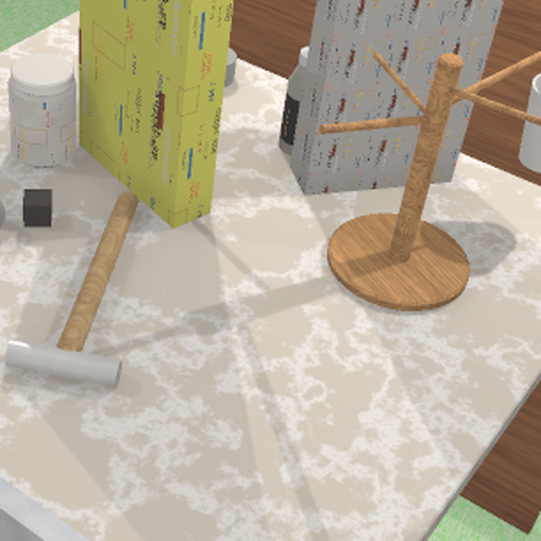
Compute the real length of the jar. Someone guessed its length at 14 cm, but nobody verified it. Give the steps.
Distance ~ 127.6 cm
Edge pixels: (43, 53), (43, 167)
Size in pixels = 167 - 53 = 114 px
Focal length ~ 1080 px
Real size = distance * size in pixels / focal length = 127.6 * 114 / 1080 = 13.5 cm
